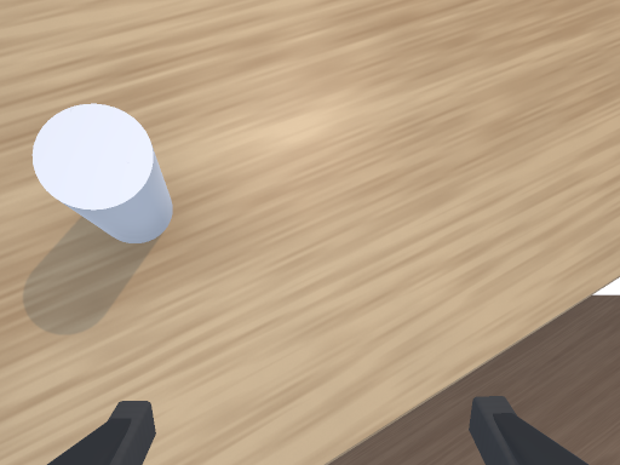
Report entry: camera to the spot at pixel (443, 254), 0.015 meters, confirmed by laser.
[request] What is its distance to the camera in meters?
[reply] That 0.015 meters doesn't fit this picture. I'd estimate 0.252 meters.
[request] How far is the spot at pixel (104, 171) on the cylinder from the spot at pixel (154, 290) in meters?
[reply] 0.09 meters.
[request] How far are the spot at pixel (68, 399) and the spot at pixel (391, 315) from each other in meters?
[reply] 0.167 meters.
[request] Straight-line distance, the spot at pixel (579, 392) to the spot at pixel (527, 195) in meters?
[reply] 0.703 meters.
